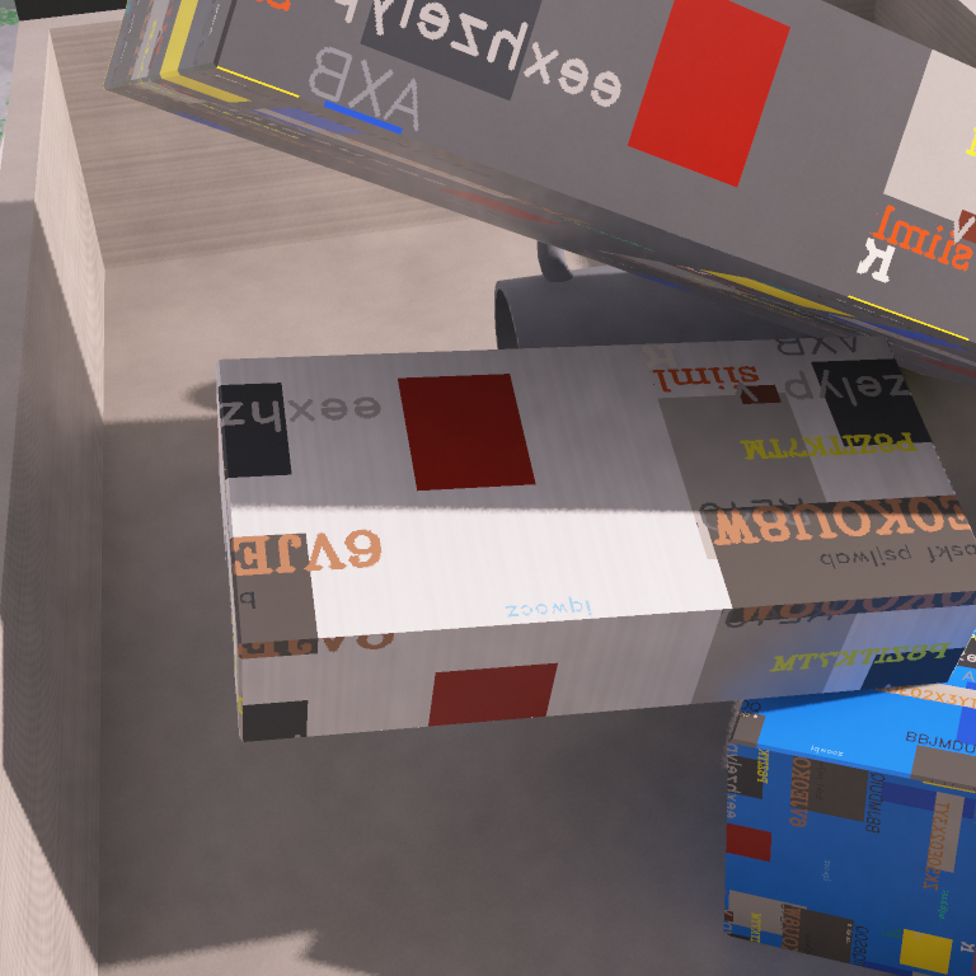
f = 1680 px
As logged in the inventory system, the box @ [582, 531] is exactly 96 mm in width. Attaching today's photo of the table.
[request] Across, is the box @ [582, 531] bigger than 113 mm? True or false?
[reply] False.
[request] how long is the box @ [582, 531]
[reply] About 182 mm.
